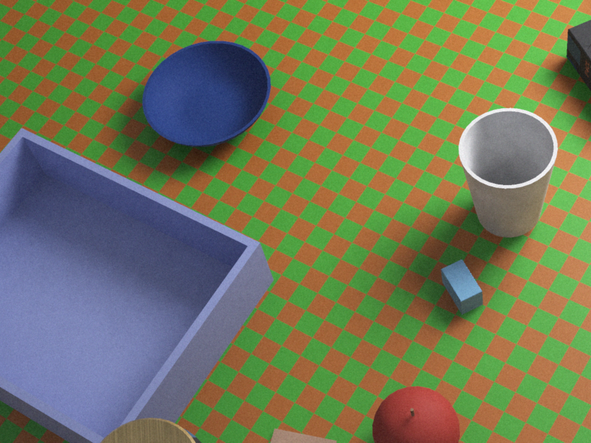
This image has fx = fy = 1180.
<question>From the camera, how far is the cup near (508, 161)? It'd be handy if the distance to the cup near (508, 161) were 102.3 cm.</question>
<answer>The distance from the camera to the cup near (508, 161) is 100.8 cm.</answer>
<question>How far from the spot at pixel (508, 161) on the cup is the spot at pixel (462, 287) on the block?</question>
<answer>The vector from the spot at pixel (462, 287) on the block to the spot at pixel (508, 161) on the cup has a length of 12.3 cm.</answer>
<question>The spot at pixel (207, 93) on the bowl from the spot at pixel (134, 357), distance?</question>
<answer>As the crow flies, the spot at pixel (207, 93) on the bowl to the spot at pixel (134, 357) is 27.9 cm.</answer>
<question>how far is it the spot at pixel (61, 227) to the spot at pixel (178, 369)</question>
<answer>As the crow flies, the spot at pixel (61, 227) to the spot at pixel (178, 369) is 22.3 cm.</answer>
